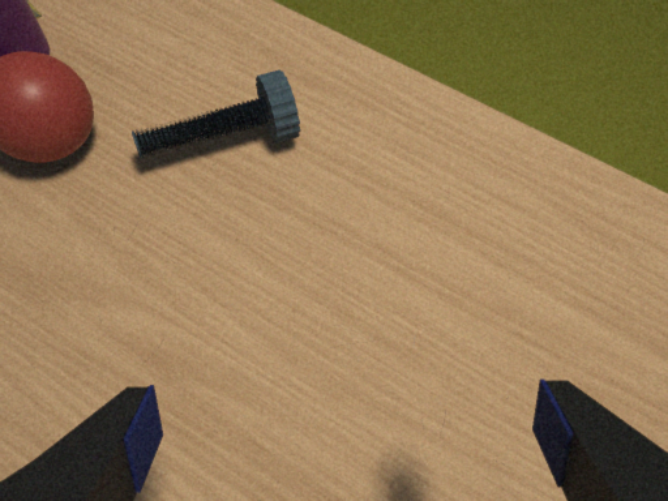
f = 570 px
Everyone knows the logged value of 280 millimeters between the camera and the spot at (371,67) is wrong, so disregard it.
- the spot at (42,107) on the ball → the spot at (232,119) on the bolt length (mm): 93
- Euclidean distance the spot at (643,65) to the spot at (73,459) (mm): 1428
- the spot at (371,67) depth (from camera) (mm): 362
